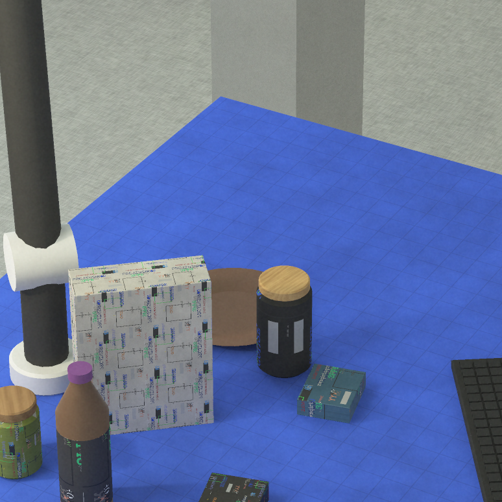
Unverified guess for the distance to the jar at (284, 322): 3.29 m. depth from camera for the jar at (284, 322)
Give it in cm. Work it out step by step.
Actual size ~ 15.2 cm
Edge pixels: (284, 265), (284, 377)
Size in the image = 377 - 265 = 112 px
Focal length ~ 2460 px
Depth = focal length * actual size / size in the image = 2460 * 15.2 / 112 = 333.9 cm
